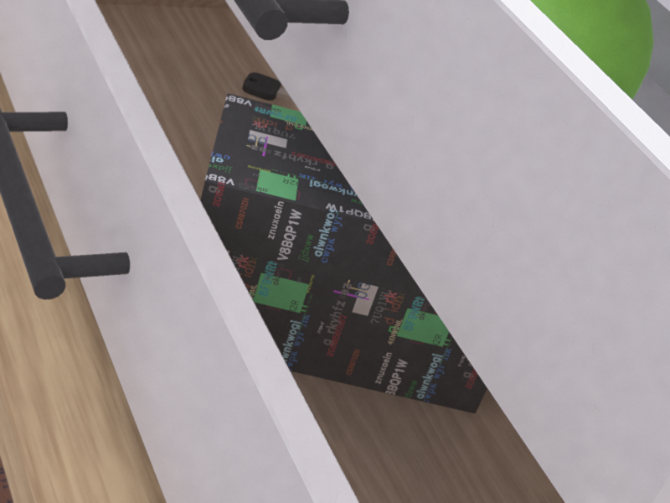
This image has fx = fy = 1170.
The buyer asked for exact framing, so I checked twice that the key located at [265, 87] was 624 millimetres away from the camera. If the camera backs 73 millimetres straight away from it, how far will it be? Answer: 697 millimetres
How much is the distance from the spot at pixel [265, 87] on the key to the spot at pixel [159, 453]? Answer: 275 millimetres
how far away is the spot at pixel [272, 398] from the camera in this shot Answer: 320 millimetres
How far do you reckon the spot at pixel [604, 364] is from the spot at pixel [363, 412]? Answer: 184 millimetres
